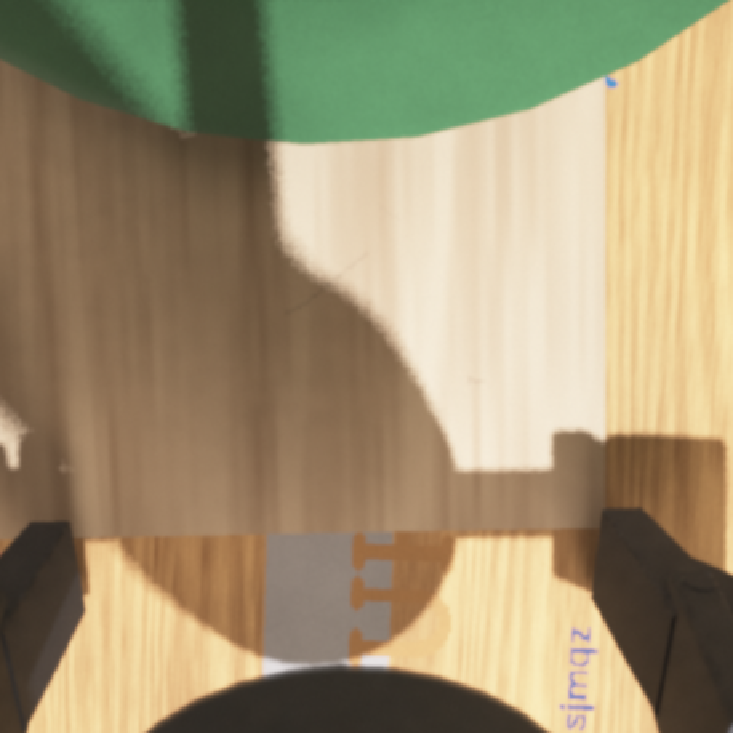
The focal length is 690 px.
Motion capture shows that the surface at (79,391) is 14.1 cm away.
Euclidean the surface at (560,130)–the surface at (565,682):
11.5 cm
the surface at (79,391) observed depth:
14.1 cm
